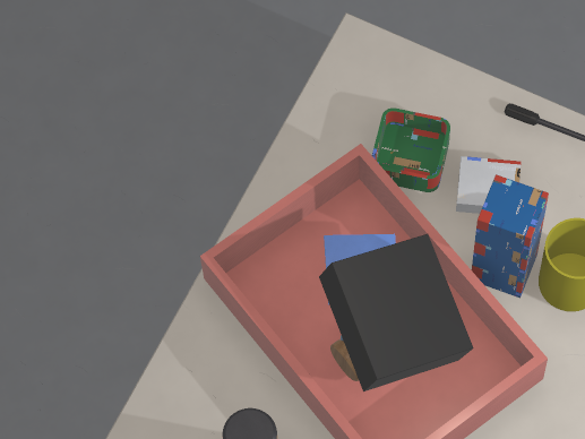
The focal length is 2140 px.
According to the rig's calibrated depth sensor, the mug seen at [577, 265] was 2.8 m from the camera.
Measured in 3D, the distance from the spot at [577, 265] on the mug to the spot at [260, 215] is 0.42 m.
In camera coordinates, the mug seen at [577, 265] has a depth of 2.8 m.
